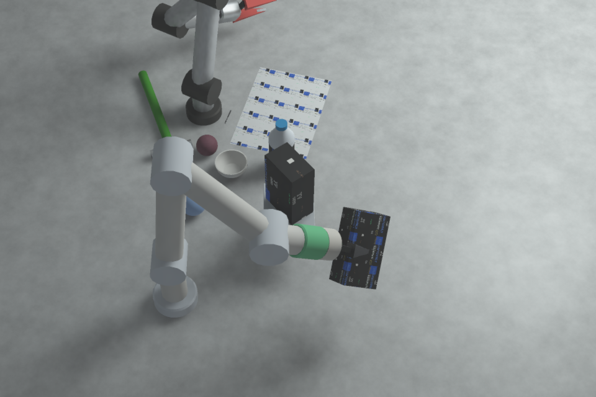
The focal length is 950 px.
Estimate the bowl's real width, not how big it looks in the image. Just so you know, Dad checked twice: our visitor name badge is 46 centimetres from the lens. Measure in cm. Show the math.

Depth ≈ 247.0 cm
Endpoints: (215, 163), (247, 163)
Size in pixels = 247 − 215 = 32 px
Real size = depth × size in pixels ÷ focal length = 247.0 × 32 ÷ 950 = 8.3 cm
